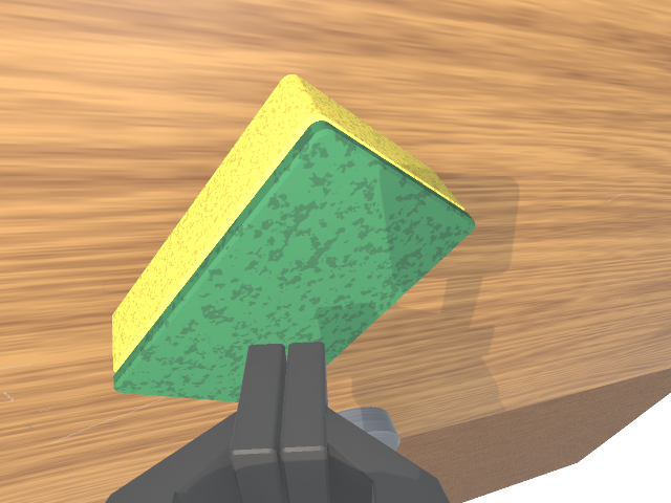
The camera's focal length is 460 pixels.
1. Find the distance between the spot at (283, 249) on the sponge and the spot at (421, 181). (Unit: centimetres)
Around 4.8 cm, point to point.
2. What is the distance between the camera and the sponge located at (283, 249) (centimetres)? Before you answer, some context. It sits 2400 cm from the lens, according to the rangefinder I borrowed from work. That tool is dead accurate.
It looks closer to 13.2 cm, so I'd double-check that 2400 cm.
